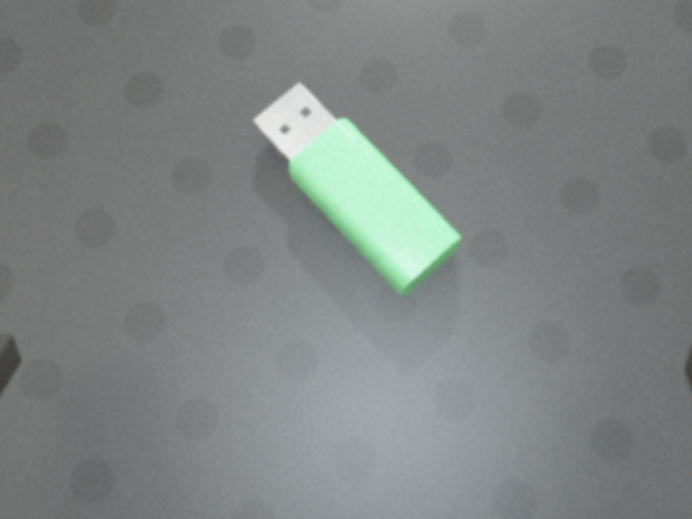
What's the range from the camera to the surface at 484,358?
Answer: 151 mm
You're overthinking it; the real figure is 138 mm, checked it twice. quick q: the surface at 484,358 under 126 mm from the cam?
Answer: no
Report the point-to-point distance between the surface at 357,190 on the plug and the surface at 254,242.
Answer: 22 mm
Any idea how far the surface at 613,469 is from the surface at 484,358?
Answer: 28 mm
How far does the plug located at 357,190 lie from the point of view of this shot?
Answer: 137 mm
